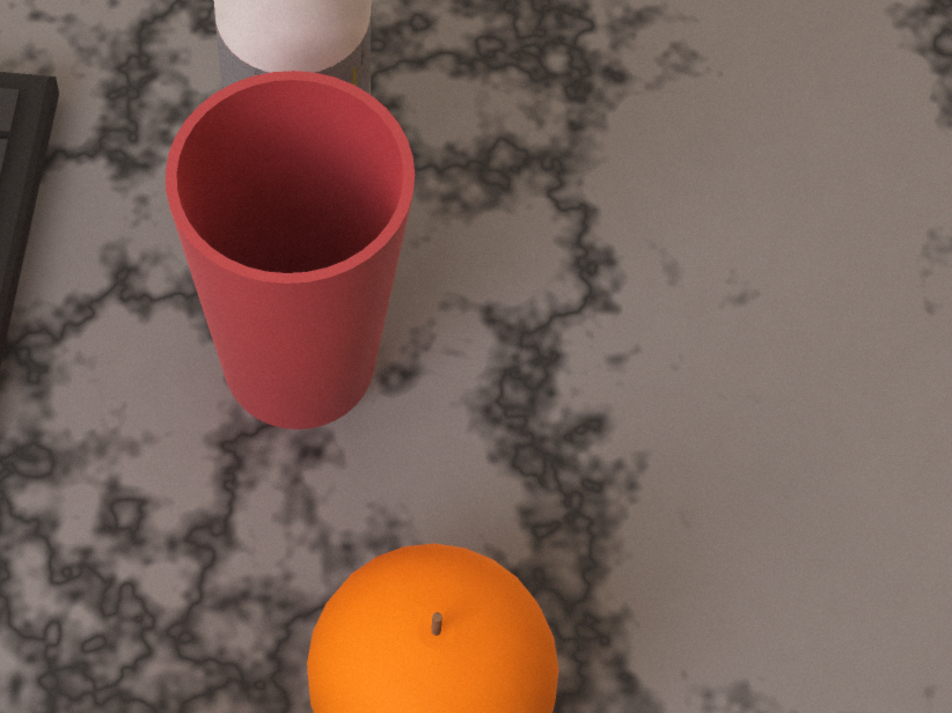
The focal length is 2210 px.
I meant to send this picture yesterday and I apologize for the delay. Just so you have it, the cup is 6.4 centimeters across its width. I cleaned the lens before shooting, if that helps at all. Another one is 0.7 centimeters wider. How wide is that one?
7.1 centimeters.
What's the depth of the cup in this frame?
67.2 centimeters.
